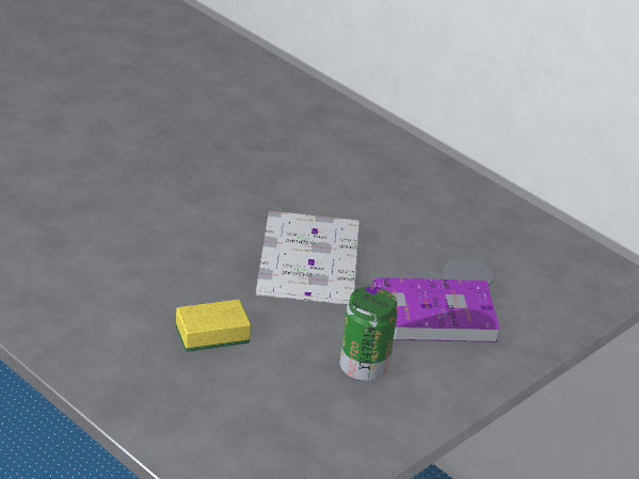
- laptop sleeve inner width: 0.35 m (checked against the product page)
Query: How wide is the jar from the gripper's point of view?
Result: 0.07 m
